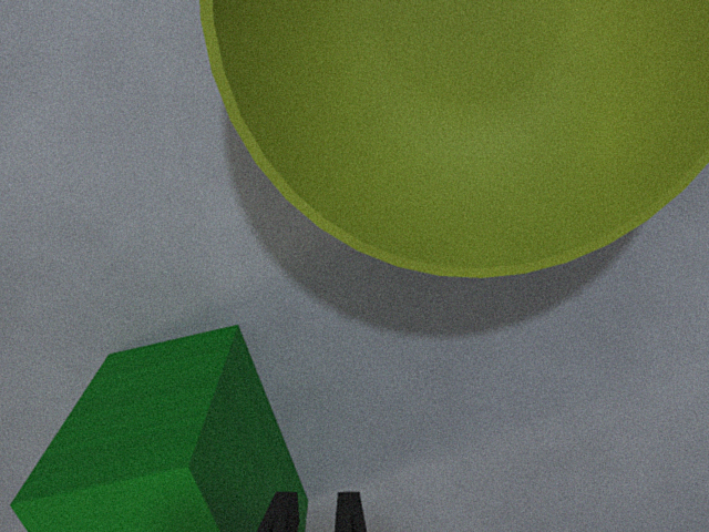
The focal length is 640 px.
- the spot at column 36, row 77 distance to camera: 201 mm
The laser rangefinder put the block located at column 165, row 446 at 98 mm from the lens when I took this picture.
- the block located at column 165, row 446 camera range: 98 mm
